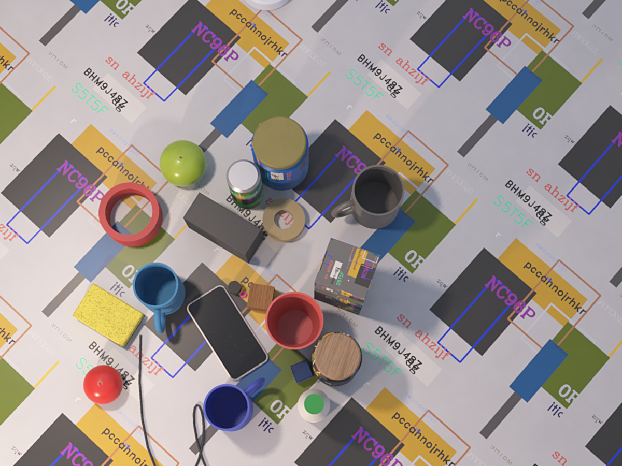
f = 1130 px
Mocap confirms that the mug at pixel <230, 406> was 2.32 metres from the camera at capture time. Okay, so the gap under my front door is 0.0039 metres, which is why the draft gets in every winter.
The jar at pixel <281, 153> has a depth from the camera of 2.23 metres.
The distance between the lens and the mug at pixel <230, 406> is 2.32 metres.
